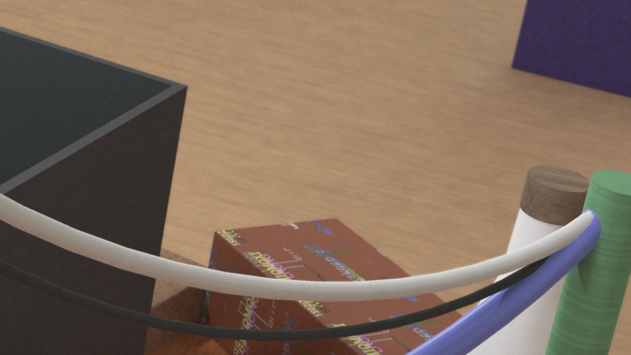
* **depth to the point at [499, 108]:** 400 cm
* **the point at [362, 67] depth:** 409 cm
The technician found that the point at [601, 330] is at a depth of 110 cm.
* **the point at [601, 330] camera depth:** 110 cm
